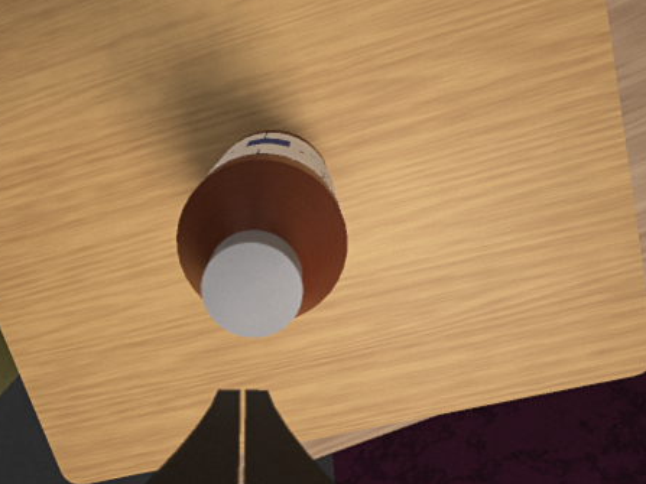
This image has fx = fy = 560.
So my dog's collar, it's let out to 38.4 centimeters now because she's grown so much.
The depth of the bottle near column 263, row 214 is 18.3 centimeters.
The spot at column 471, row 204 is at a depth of 31.9 centimeters.
